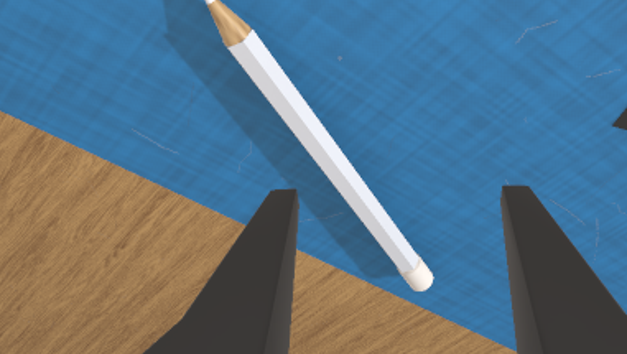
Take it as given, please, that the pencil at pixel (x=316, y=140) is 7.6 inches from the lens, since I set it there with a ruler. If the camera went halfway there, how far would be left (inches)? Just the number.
3.8
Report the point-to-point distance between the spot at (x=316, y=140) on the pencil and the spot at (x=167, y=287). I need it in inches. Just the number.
47.9
